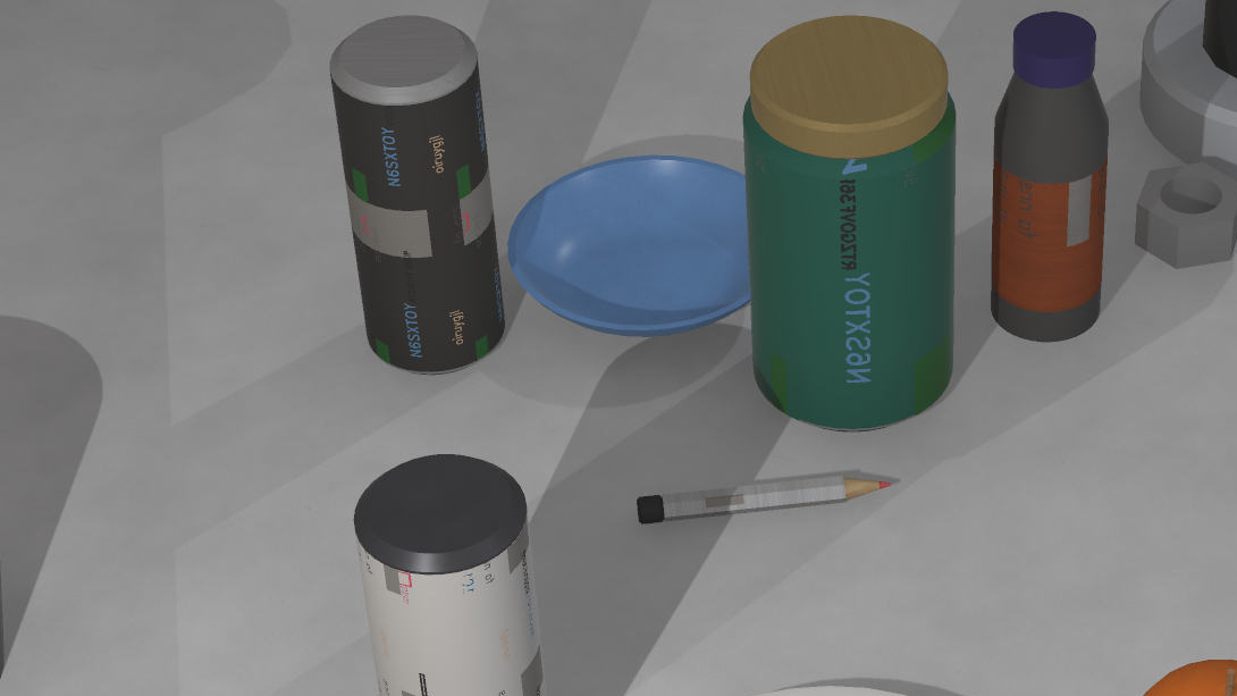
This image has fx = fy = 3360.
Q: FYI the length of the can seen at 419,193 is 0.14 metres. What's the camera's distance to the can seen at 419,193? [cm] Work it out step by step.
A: True span = 14.0 cm (from the question)
Opposite edges: (398, 16), (436, 373)
Span in pixels = √((436 - 398)² + (373 - 16)²) = 359 px
Distance = focal length × true span / span in pixels = 3360 × 14.0 / 359 = 131.0 cm
